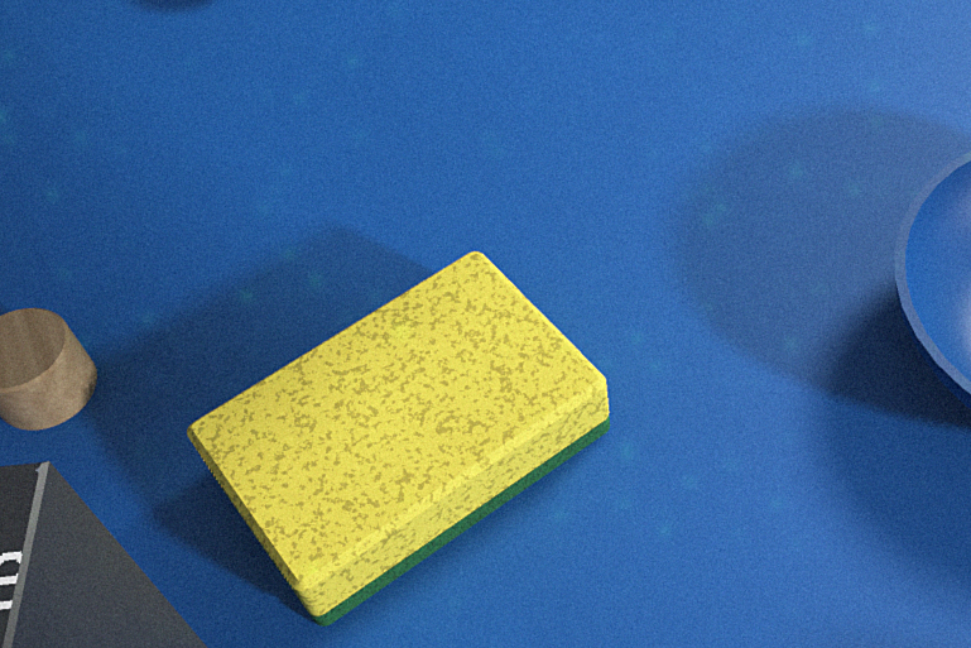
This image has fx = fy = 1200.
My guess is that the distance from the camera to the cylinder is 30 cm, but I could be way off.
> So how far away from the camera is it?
about 35.9 cm
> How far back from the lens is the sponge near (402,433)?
about 33.2 cm
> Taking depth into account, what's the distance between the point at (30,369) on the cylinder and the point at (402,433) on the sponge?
about 11.9 cm
